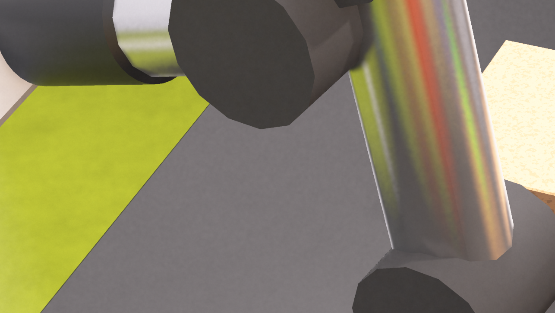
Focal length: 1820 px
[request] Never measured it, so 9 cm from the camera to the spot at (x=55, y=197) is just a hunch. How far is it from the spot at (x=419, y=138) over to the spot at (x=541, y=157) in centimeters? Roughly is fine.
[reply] Roughly 26 cm
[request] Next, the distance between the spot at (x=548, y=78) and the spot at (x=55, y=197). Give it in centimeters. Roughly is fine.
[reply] Roughly 122 cm
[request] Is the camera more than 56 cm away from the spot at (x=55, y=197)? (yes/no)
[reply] Yes
